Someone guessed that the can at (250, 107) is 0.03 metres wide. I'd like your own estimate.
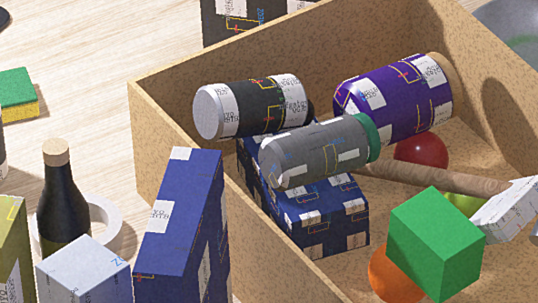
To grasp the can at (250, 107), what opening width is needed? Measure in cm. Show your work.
Distance from the camera ≈ 386.1 cm
Edges: (246, 80), (254, 135)
Size in the image = √((254 − 246)² + (135 − 80)²) = 56 px
Focal length ≈ 3340 px
Physical size = distance from the camera × size in the image / focal length = 386.1 × 56 / 3340 = 6.5 cm
